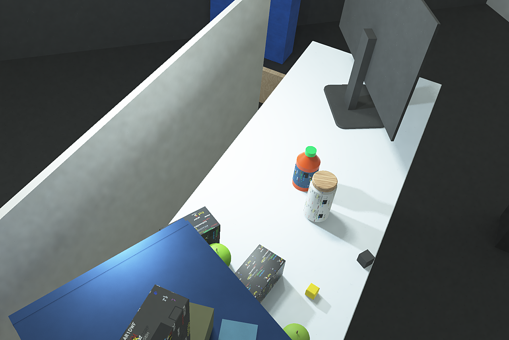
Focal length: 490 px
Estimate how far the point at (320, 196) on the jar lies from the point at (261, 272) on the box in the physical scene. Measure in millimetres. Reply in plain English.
About 249 mm, straight-line.
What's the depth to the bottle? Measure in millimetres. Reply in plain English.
1317 mm or so.
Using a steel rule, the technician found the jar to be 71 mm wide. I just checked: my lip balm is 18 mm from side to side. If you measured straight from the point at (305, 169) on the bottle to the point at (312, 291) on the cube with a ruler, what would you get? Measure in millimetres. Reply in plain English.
Straight line: 358 mm.
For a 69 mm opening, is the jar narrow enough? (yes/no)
no
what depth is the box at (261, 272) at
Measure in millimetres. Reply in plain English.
1212 mm from the camera.
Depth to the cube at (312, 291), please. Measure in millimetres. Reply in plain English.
1237 mm from the camera.
